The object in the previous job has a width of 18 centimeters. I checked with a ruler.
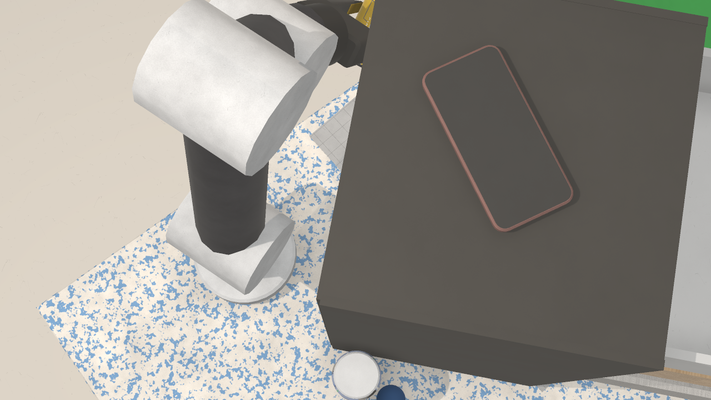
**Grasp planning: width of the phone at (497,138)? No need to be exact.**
Something like 7 centimeters.

